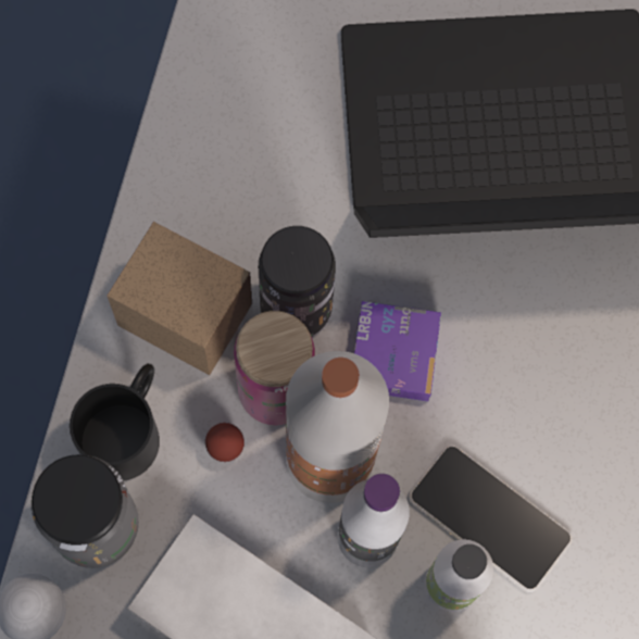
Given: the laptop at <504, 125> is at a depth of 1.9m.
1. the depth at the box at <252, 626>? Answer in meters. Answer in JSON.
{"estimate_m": 1.7}
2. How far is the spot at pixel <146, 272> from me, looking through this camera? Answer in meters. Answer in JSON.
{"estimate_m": 1.7}
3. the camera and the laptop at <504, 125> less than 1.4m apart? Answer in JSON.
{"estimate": false}
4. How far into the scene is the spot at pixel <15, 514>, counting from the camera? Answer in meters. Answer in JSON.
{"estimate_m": 2.7}
